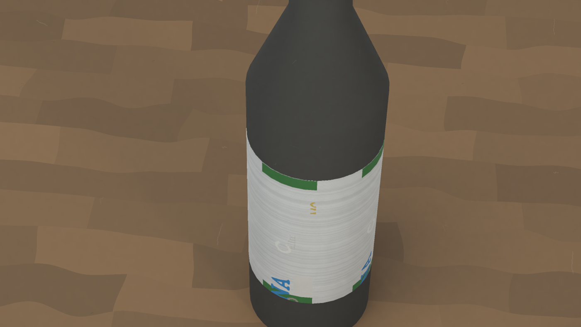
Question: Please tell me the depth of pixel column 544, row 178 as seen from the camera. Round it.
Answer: Its depth is about 86 cm.

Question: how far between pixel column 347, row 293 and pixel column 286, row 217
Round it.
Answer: Approximately 8 cm.

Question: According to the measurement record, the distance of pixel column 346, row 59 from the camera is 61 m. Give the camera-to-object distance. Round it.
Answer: That 61 m doesn't fit this picture. I'd estimate 61 cm.

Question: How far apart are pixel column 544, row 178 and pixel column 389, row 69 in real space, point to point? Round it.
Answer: ~15 cm

